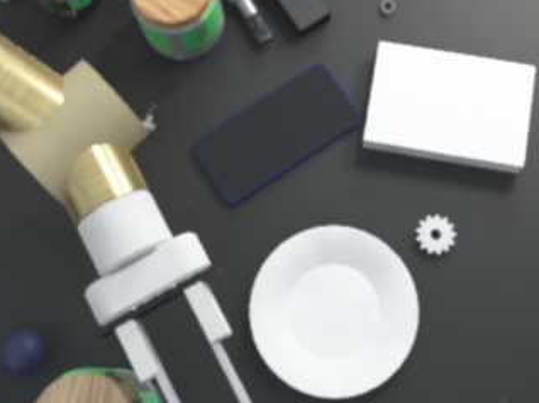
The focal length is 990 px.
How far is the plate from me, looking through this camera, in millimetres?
Around 917 millimeters.
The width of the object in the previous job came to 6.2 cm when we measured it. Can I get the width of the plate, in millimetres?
Probably around 153 millimeters.
